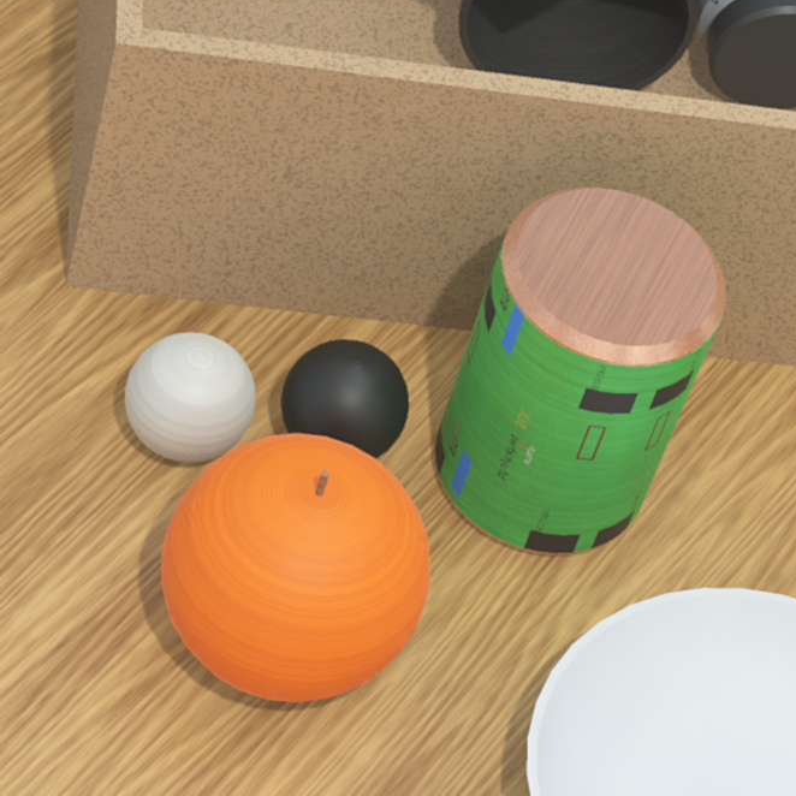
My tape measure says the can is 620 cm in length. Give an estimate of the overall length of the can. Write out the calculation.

620 cm can't be right, so I'll go by the picture.
Depth ≈ 113.5 cm
Edges: (506, 543), (644, 198)
Size in the image = √((644 - 506)² + (543 - 198)²) = 372 px
Focal length ≈ 3450 px
True size = depth · size in the image / focal length = 113.5 · 372 / 3450 = 12.2 cm
